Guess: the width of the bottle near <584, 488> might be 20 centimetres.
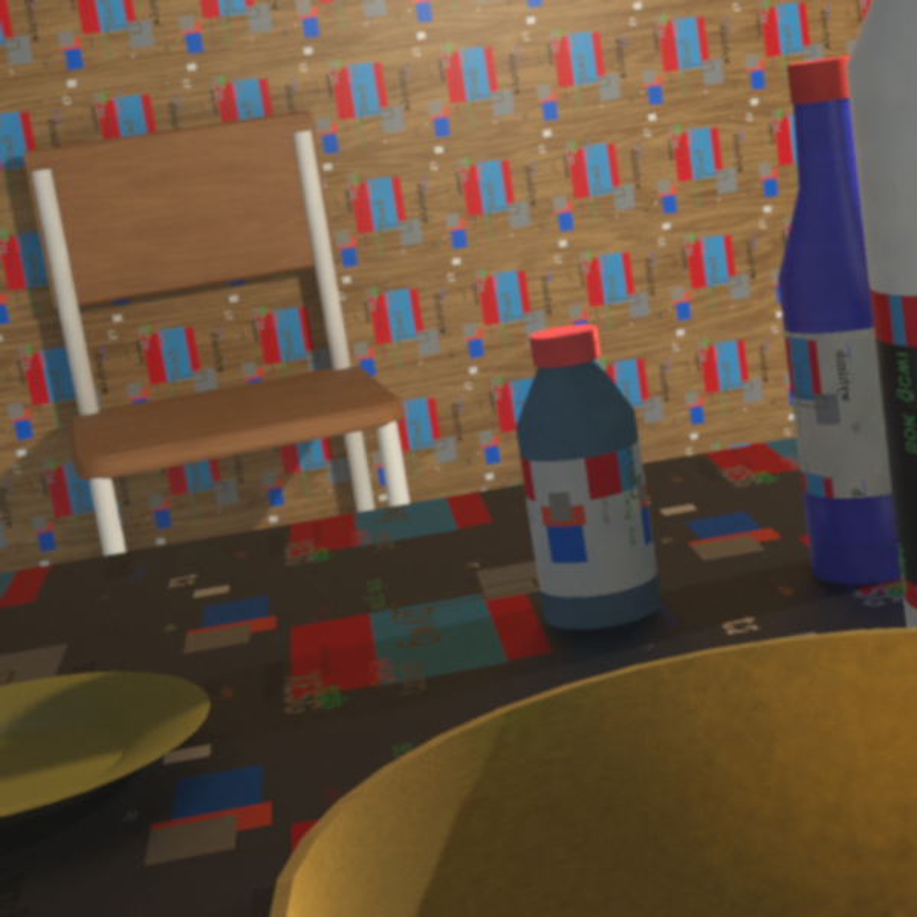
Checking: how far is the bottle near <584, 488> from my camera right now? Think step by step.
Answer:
True span ≈ 5.2 cm
Opposite edges: (525, 485), (642, 468)
Span in pixels = √((642 − 525)² + (485 − 468)²) = 118 px
Focal length ≈ 1920 px
Depth = focal length × true span ÷ span in pixels = 1920 × 5.2 ÷ 118 = 84.6 cm
